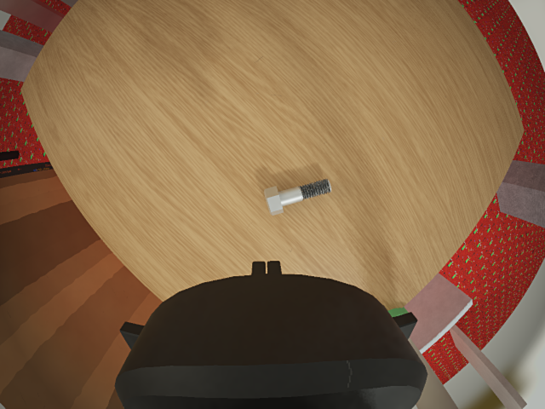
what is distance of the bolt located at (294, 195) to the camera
Approximately 8.2 inches
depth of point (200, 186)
Approximately 8.8 inches
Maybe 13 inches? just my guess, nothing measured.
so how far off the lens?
Approximately 8.8 inches
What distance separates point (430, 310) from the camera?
Approximately 37.7 inches
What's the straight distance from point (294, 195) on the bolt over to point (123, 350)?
Approximately 20 inches
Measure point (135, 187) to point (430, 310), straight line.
Approximately 60.5 inches
